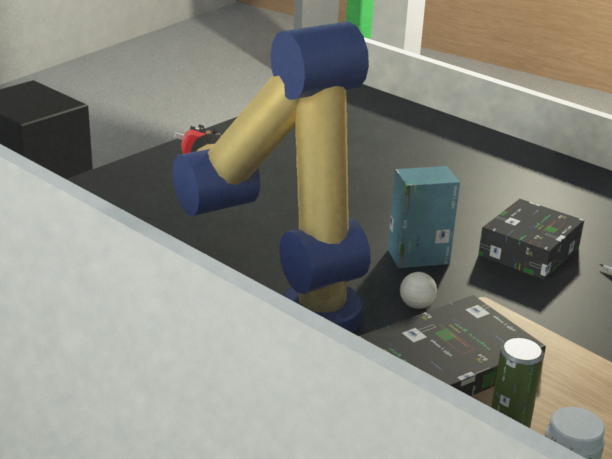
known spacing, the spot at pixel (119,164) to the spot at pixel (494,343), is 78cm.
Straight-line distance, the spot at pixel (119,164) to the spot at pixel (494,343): 78cm.
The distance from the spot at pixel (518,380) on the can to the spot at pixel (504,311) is 29.6cm.
